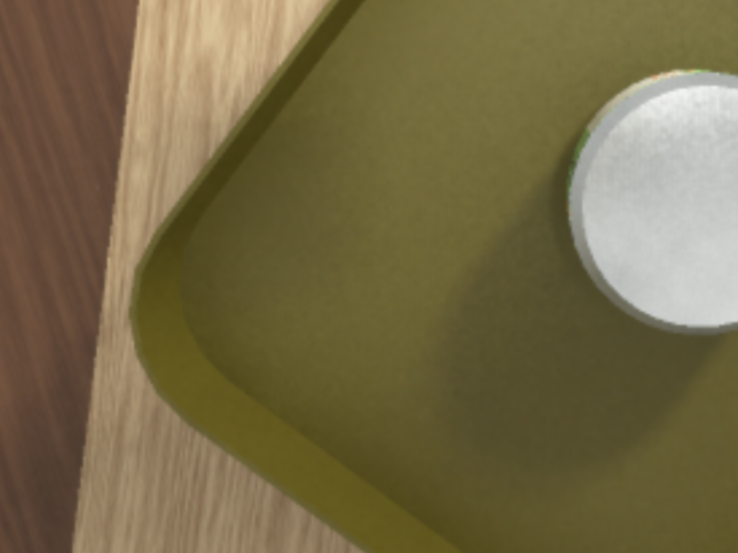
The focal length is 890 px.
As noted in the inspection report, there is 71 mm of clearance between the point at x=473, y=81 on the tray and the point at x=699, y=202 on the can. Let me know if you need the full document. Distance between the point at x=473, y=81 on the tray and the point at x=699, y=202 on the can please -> 71 mm
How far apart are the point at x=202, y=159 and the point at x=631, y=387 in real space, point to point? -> Around 139 mm
